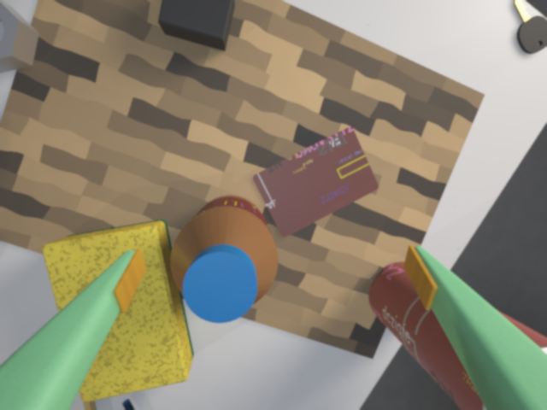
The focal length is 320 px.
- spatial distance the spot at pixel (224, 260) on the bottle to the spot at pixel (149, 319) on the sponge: 12 cm
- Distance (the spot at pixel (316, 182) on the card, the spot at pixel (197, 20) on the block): 14 cm
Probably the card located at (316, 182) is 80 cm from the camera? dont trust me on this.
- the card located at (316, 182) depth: 25 cm
